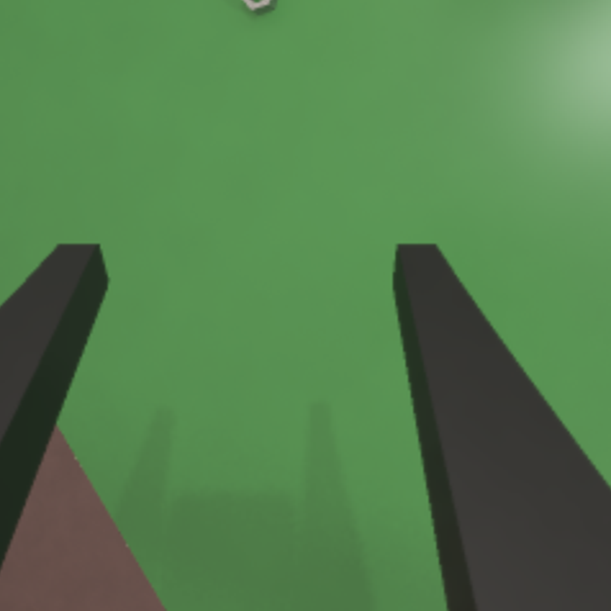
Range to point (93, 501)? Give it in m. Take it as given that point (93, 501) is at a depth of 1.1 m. Depth: 1.1 m.
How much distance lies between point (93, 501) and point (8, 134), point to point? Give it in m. Straight line: 0.962 m.
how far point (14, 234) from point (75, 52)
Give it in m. Straight line: 0.09 m.
